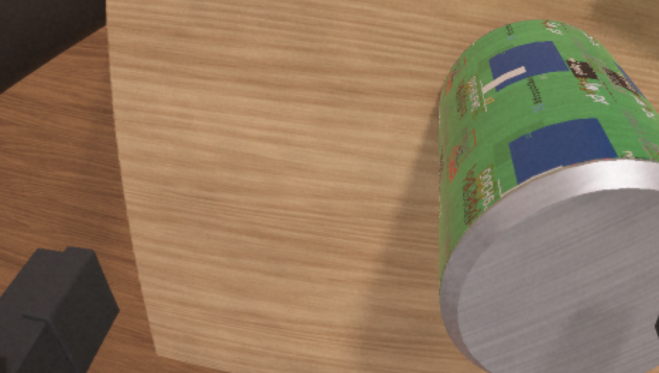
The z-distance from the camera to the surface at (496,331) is 12.5 centimetres.
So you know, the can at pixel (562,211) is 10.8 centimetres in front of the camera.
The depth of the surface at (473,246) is 11.8 centimetres.
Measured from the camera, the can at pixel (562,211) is 10.8 centimetres away.
